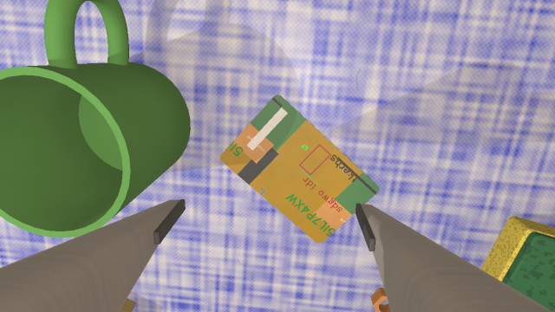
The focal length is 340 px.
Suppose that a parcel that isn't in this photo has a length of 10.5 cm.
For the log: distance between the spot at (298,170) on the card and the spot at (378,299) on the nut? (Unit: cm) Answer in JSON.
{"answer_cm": 10.1}

